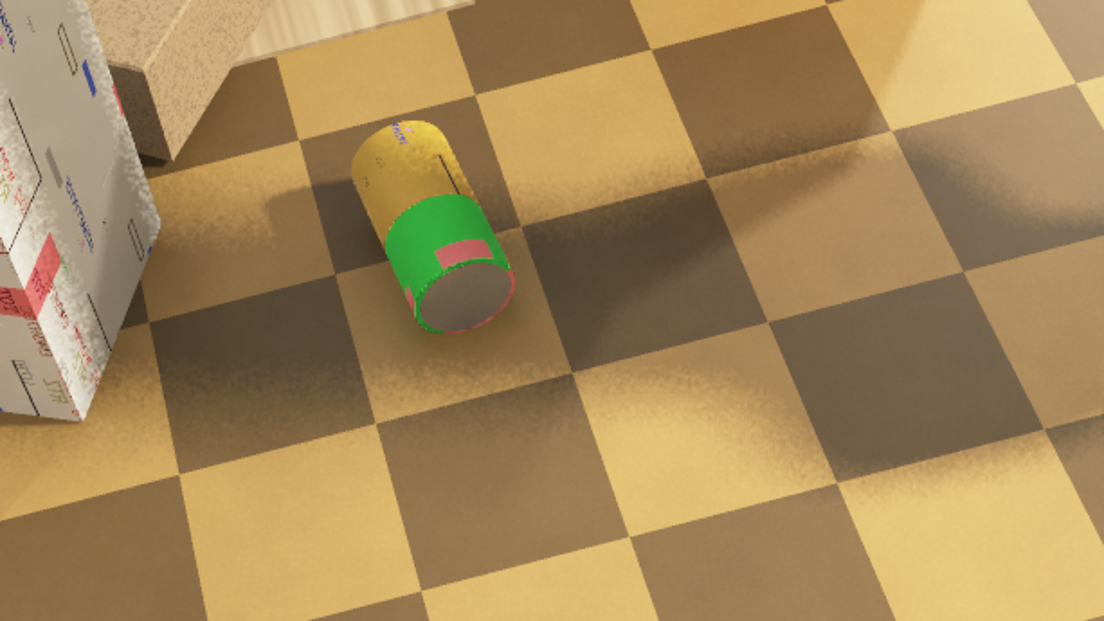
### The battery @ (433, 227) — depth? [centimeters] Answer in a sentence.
The depth is 48.1 cm.

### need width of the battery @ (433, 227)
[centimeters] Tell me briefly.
2.5 cm

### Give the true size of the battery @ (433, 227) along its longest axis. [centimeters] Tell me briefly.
Estimated 5.5 cm.

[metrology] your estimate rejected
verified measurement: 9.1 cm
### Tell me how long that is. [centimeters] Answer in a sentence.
You said it's 9.1 cm.

